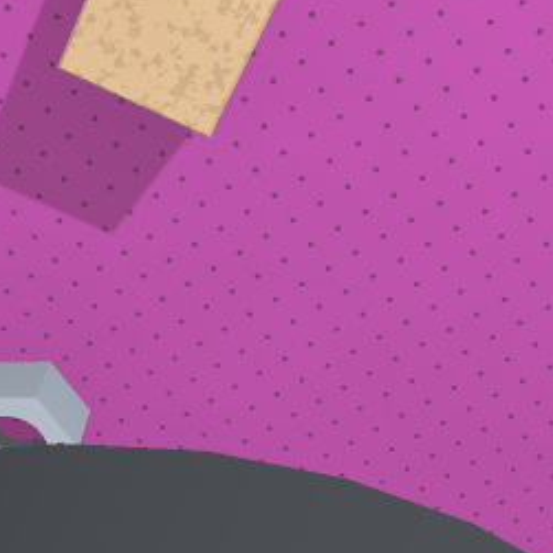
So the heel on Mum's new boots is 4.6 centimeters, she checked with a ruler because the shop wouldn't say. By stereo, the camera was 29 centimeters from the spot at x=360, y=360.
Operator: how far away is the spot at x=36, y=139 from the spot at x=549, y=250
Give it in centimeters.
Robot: 14 centimeters
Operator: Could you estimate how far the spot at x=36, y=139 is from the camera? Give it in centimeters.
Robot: 26 centimeters
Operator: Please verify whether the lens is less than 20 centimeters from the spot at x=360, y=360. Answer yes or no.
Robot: no
